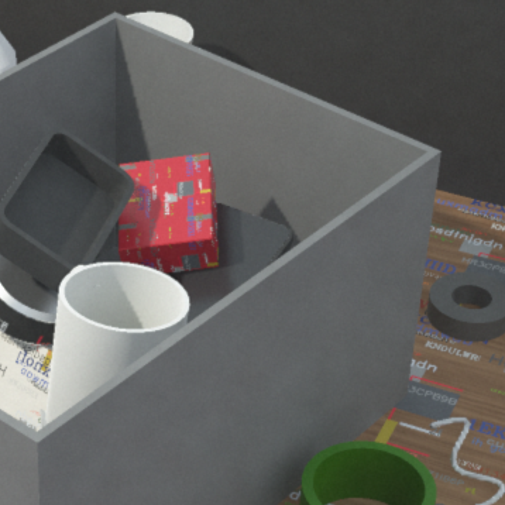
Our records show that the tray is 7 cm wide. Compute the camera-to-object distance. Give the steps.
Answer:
Actual span = 7.0 cm (given)
Opposite edges: (14, 179), (104, 240)
Span in pixels = √((104 - 14)² + (240 - 179)²) = 109 px
Focal length ≈ 1740 px
Depth = focal length × actual span / span in pixels = 1740 × 7.0 / 109 = 111.7 cm
